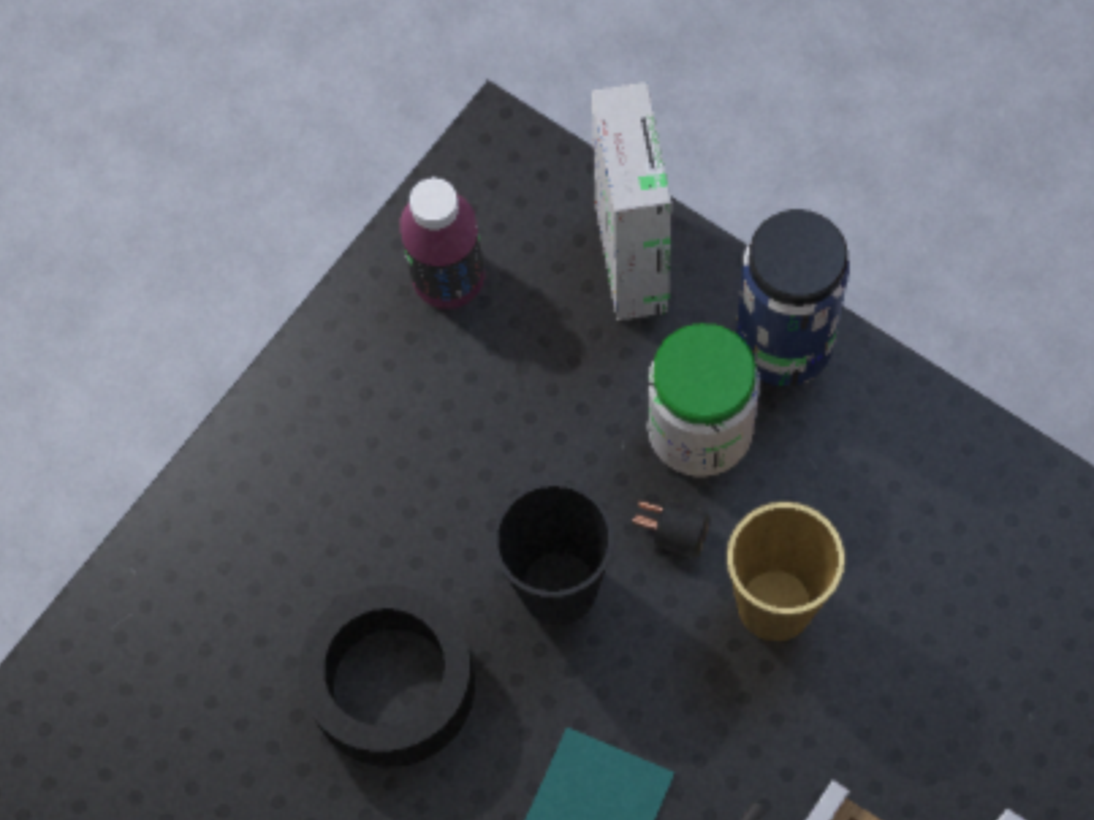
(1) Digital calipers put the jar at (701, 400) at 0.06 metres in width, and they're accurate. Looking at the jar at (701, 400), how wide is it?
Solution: 0.06 metres
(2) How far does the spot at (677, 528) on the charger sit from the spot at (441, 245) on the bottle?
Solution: 0.22 metres
